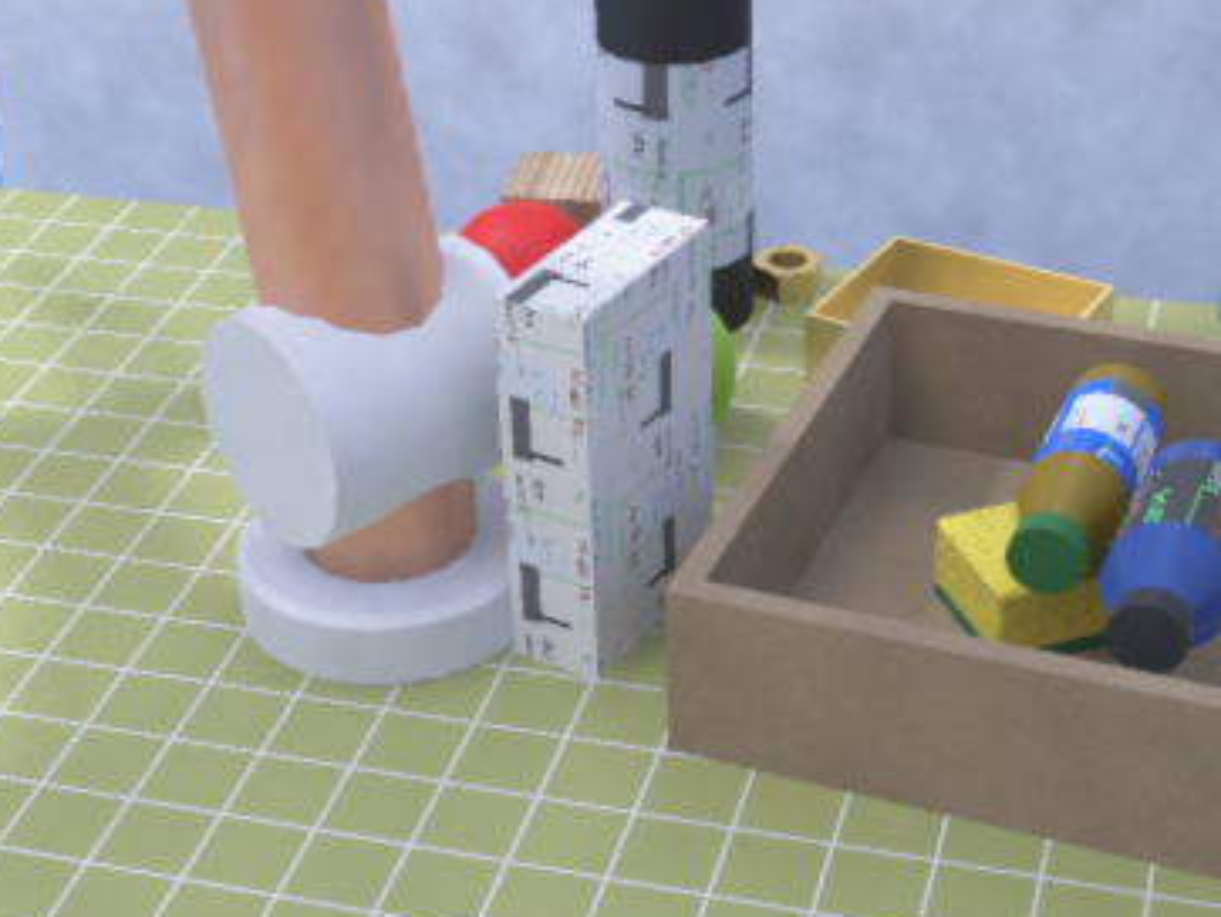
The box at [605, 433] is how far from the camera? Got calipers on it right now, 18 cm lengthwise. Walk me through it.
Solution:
Real size ≈ 18.0 cm (as stated)
Opposite edges: (601, 217), (607, 669)
Size in the image = √((607 - 601)² + (669 - 217)²) = 452 px
Focal length ≈ 2490 px
Distance = focal length · real size / size in the image = 2490 · 18.0 / 452 = 99.2 cm
